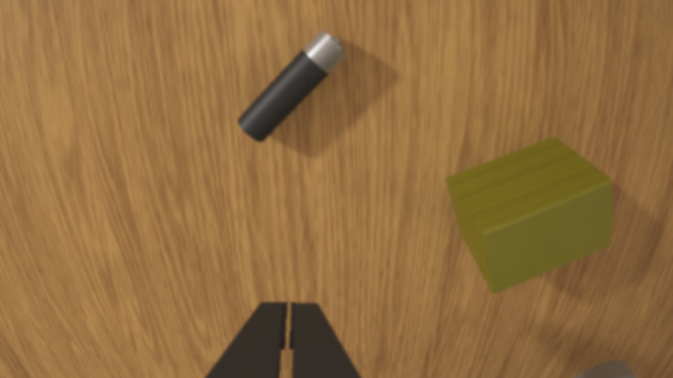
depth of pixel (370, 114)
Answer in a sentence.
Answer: Seen from the camera, pixel (370, 114) lies at a depth of 6.9 inches.
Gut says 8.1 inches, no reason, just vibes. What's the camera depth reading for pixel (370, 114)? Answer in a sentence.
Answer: The camera sees pixel (370, 114) at a depth of 6.9 inches.
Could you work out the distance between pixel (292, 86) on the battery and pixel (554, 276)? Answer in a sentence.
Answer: Measured in 3D, the distance from pixel (292, 86) on the battery to pixel (554, 276) is 7.1 inches.
